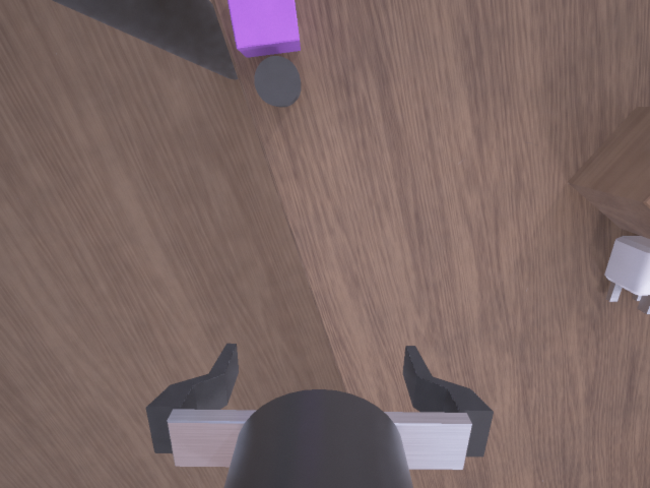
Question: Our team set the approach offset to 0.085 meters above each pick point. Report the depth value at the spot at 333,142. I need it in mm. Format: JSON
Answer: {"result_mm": 229}

